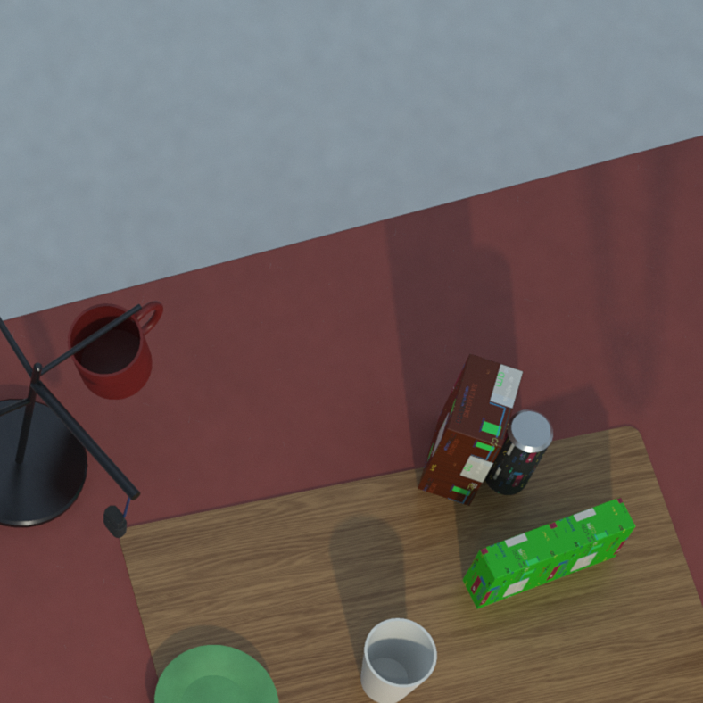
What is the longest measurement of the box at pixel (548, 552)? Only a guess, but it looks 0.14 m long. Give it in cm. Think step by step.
Depth ≈ 349.5 cm
Edges: (465, 584), (632, 521)
Apparent size = √((632 − 465)² + (584 − 521)²) = 178 px
Focal length ≈ 3070 px
True size = depth × apparent size / focal length = 349.5 × 178 / 3070 = 20.3 cm
